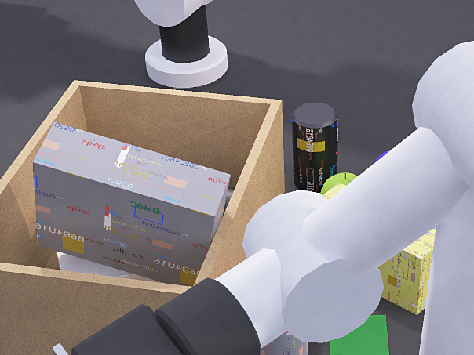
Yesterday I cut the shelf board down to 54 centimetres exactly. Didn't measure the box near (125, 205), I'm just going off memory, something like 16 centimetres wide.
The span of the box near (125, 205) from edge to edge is 20.9 centimetres.
